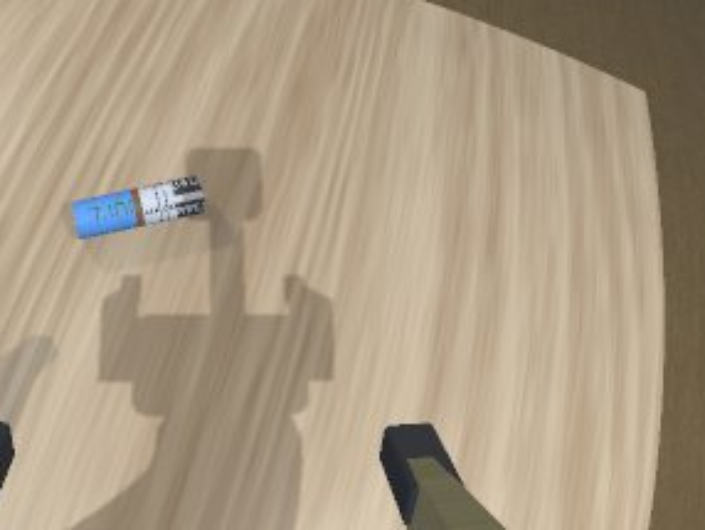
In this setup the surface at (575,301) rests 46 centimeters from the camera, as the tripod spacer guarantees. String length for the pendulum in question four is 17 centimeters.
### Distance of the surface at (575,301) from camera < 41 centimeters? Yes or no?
no

